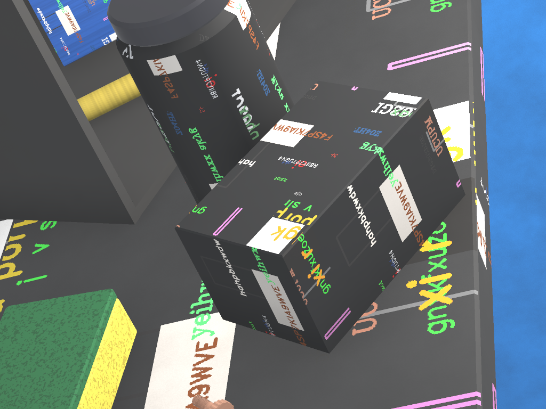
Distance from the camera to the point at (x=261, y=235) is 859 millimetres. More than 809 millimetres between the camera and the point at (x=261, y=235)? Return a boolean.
True
